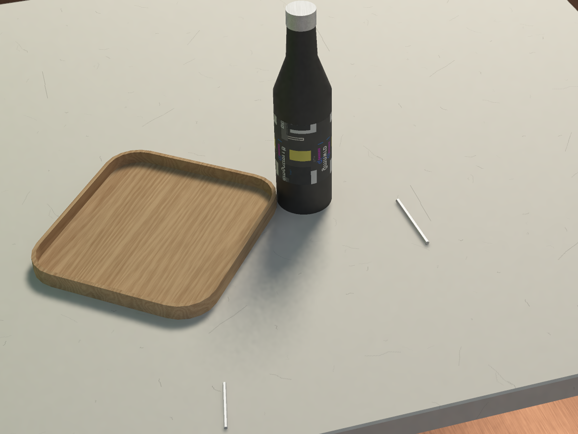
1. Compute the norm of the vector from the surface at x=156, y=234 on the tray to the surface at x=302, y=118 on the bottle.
Around 19.9 cm.
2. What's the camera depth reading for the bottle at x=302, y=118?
Around 118 cm.
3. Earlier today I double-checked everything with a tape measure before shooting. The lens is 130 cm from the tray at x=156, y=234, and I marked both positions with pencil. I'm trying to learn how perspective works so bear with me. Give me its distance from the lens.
130 cm.
